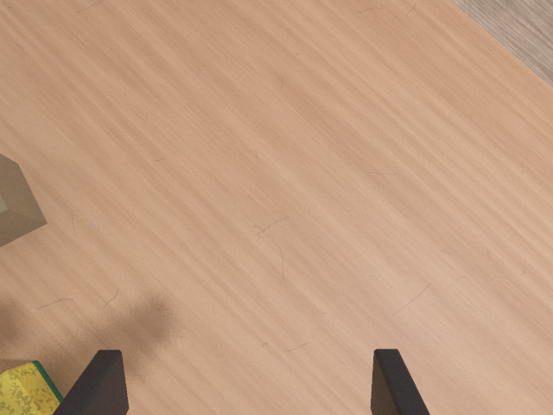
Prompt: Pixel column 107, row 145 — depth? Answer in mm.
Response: 276

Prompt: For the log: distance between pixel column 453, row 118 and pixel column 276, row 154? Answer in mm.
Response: 144

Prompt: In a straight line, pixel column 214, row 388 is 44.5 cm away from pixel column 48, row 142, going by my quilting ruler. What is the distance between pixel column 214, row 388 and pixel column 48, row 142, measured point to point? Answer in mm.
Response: 445

